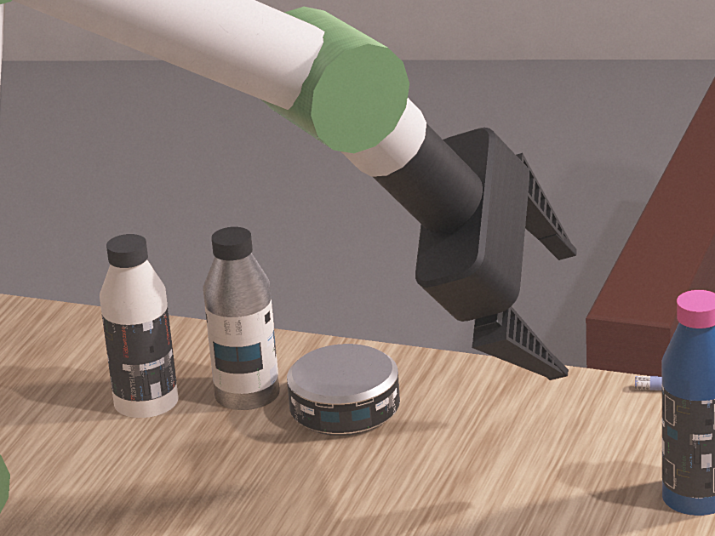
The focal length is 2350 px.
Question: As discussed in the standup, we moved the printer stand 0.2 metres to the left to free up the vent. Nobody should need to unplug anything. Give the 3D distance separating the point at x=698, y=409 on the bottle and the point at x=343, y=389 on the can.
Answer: My estimate is 0.29 metres.

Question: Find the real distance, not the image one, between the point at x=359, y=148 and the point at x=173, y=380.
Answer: Straight line: 0.45 metres.

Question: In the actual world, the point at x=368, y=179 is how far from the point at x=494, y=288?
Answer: About 2.74 metres.

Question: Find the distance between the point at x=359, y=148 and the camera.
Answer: The point at x=359, y=148 sits about 1.42 metres away.

